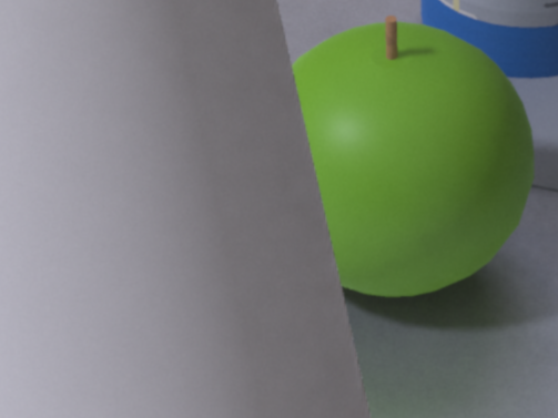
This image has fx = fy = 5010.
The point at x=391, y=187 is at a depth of 107 cm.
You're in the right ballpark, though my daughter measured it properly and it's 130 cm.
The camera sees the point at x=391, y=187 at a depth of 130 cm.
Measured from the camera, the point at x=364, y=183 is 130 cm away.
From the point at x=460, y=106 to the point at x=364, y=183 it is 3 cm.
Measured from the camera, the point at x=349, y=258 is 131 cm away.
